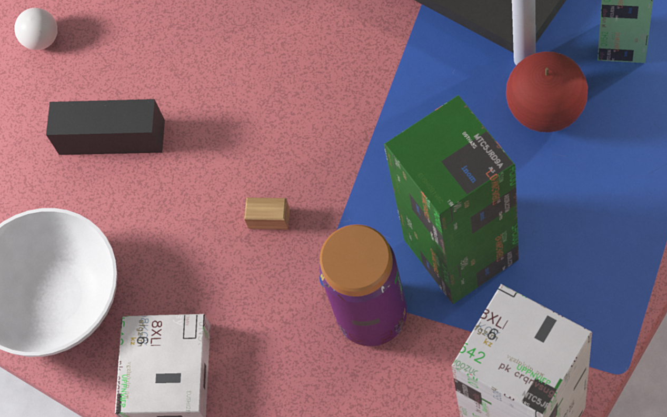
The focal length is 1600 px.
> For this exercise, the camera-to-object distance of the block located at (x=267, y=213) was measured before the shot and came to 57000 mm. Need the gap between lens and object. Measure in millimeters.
I think there's been a mix-up: it looks like 1403 mm, not 57000 mm.
